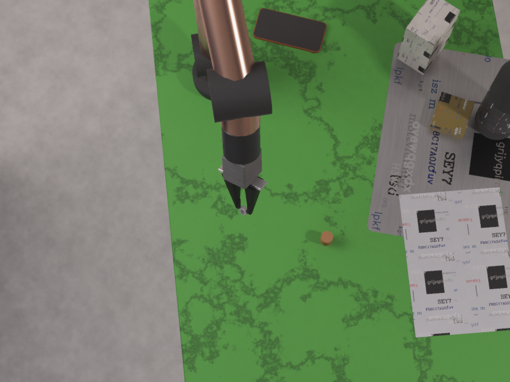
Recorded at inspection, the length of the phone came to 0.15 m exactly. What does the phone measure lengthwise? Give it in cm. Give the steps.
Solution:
True size ≈ 15.0 cm (as stated)
No estimate is needed, so the answer is 15.0 cm.
